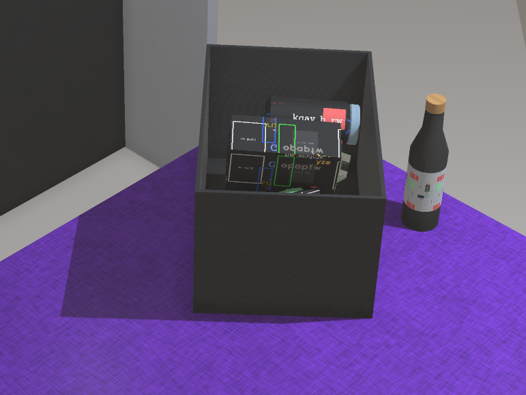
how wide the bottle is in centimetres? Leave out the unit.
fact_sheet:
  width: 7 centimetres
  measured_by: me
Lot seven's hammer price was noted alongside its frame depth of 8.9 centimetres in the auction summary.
7
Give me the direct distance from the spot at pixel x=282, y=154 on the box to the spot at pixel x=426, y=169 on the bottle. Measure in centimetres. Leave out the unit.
32
